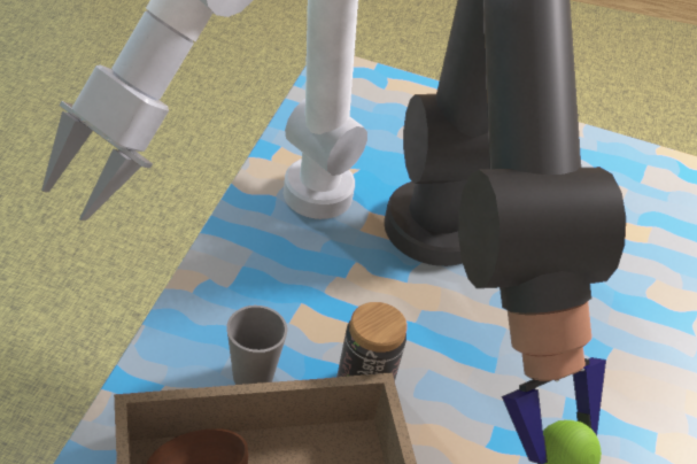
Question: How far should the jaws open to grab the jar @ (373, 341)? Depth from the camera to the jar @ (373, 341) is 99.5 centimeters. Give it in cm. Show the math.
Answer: Depth = 99.5 cm (from the question)
Edge pixels: (344, 336), (403, 348)
Size in the image = √((403 − 344)² + (348 − 336)²) = 60 px
Focal length ≈ 930 px
Actual size = depth × size in the image ÷ focal length = 99.5 × 60 ÷ 930 = 6.4 cm
